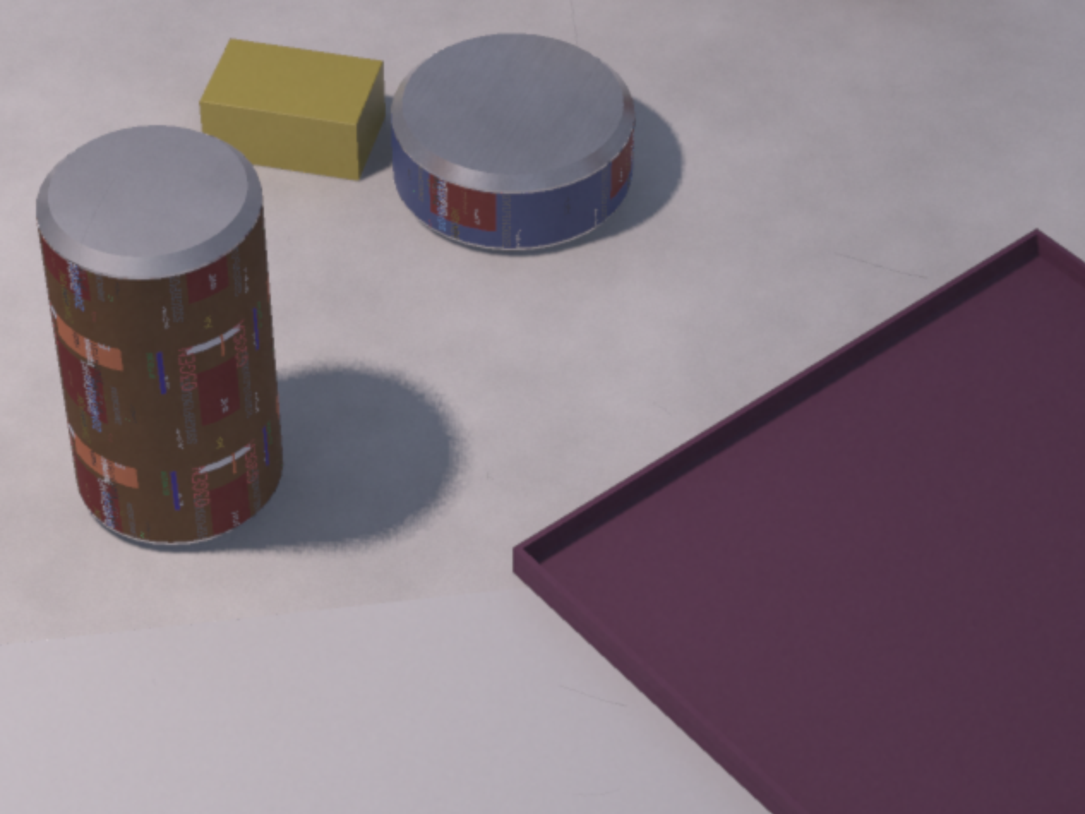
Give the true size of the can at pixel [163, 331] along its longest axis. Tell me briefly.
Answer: 13.3 cm or so.
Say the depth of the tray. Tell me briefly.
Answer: Roughly 87.4 cm.
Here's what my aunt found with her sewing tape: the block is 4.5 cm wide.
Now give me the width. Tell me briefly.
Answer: 4.5 cm wide.
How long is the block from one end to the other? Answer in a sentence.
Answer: It's 6.6 cm long.
